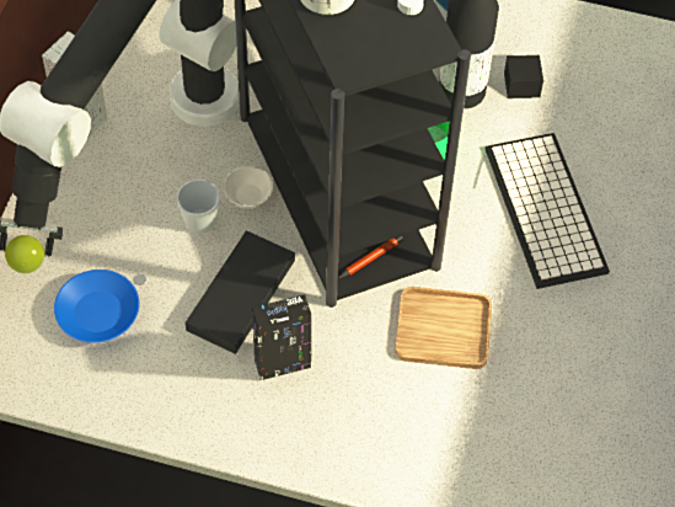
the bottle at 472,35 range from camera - 2.76 m
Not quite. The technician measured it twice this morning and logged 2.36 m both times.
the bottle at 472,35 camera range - 2.36 m
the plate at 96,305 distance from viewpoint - 2.3 m
